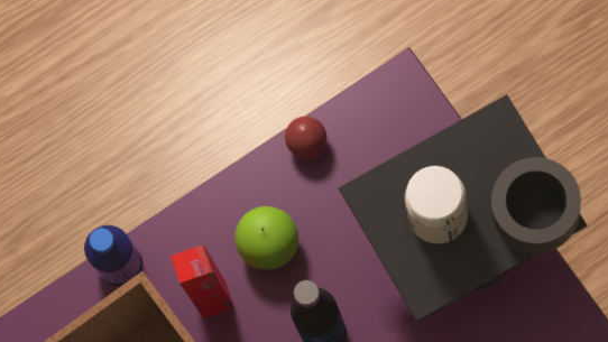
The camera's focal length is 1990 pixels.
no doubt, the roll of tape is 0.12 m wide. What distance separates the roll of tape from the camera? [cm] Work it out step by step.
Physical size ≈ 12.0 cm (given)
Endpoints: (491, 205), (580, 205)
Size in pixels = 580 - 491 = 89 px
Distance from the camera = focal length * physical size / size in pixels = 1990 * 12.0 / 89 = 268.3 cm
